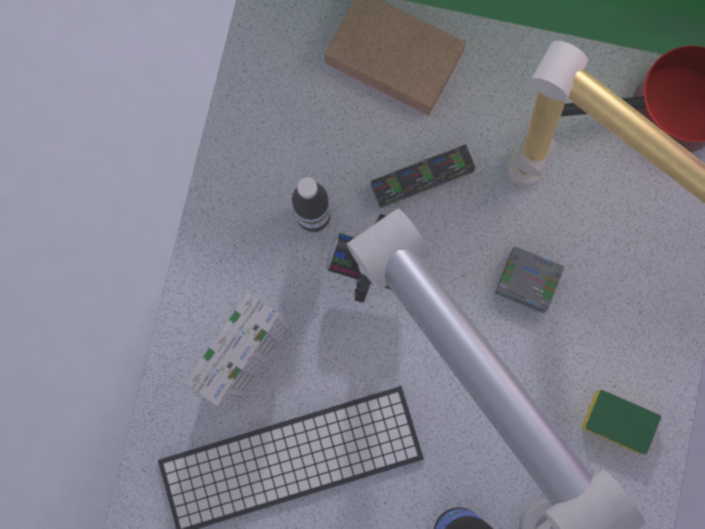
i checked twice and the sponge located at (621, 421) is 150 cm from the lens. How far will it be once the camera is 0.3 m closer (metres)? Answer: 1.2 m.
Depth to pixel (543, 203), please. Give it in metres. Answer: 1.58 m.
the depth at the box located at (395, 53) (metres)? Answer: 1.57 m.
